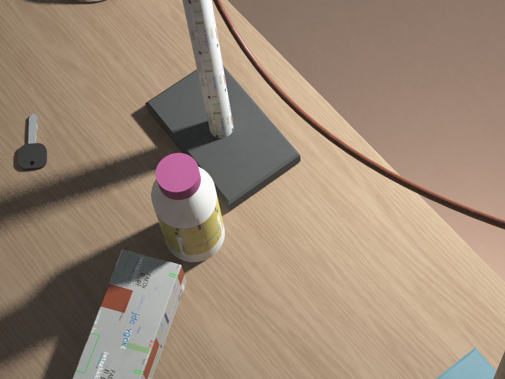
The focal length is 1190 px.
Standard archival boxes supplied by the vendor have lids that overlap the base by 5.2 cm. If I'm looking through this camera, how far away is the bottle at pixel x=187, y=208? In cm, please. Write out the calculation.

Real span ≈ 4.5 cm
Endpoints: (156, 215), (218, 199)
Span in pixels = sqrt((218 - 156)^2 + (215 - 199)^2) = 64 px
Depth = focal length * real span / span in pixels = 1190 * 4.5 / 64 = 83.7 cm
